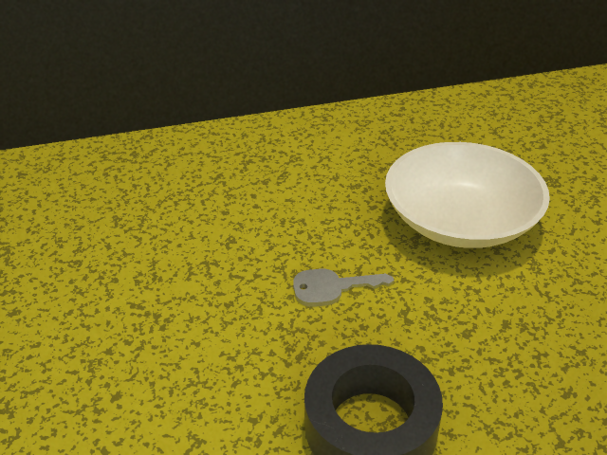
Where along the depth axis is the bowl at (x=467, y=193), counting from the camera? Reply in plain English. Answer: I'd estimate 405 mm.
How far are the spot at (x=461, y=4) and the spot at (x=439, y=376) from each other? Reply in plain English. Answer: About 260 mm apart.
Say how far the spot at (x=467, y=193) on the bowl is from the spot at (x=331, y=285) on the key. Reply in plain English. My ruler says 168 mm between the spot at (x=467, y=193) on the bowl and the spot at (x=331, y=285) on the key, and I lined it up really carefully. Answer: Straight line: 168 mm.
